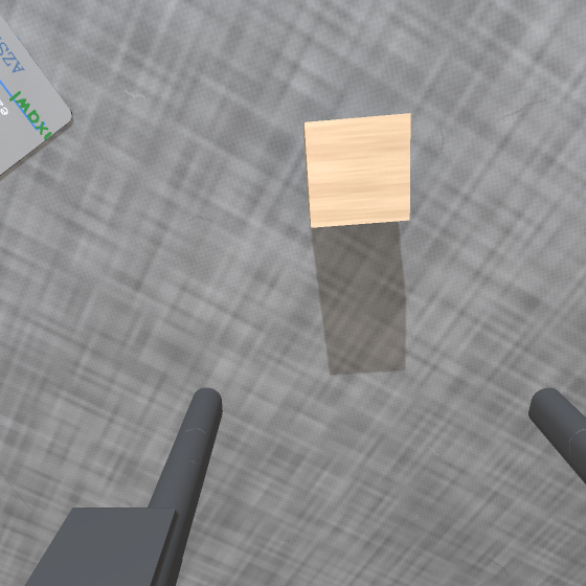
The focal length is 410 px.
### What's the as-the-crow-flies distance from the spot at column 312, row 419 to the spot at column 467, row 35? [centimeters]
Approx. 17.1 cm.

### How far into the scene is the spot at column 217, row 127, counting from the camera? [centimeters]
Approx. 15.9 cm.

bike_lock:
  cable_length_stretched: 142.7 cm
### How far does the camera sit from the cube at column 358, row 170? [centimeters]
Approx. 13.1 cm.

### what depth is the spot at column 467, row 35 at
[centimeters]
Approx. 14.8 cm.

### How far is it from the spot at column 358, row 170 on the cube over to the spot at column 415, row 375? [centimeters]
Approx. 10.4 cm.

